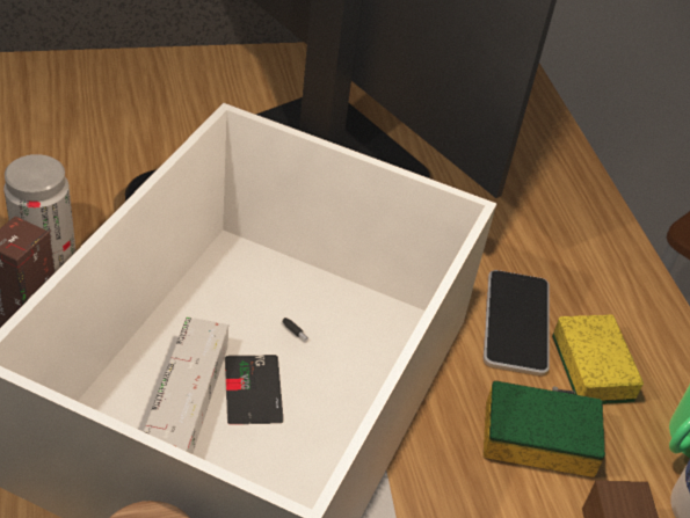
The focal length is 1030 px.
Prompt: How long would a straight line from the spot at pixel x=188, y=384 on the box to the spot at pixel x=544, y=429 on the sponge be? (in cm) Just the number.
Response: 33.9

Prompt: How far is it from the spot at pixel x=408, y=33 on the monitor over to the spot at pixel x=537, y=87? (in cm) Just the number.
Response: 43.2

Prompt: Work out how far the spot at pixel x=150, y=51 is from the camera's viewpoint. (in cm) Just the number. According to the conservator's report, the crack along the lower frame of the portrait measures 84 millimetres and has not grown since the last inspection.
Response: 141.7

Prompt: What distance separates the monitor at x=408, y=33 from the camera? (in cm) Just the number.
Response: 107.6

